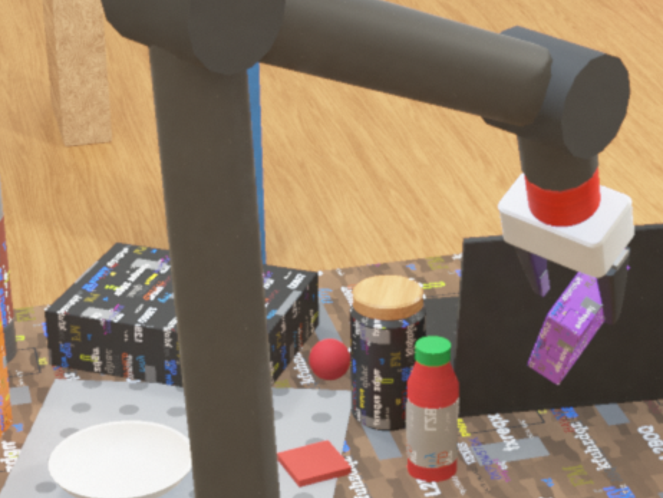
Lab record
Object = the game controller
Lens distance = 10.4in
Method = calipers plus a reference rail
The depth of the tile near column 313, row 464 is 66.6in.
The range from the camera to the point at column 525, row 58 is 48.7in.
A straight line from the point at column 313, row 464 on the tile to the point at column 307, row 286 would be 9.8in long.
